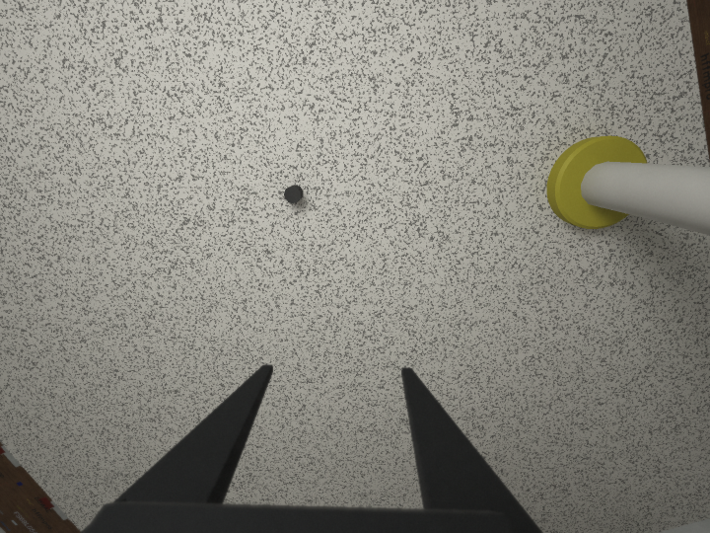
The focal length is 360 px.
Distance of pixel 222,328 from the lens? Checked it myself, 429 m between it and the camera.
It looks closer to 429 mm, so I'd double-check that 429 m.

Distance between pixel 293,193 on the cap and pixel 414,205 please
approximately 127 mm

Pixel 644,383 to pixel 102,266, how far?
approximately 657 mm

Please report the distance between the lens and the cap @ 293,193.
approximately 363 mm

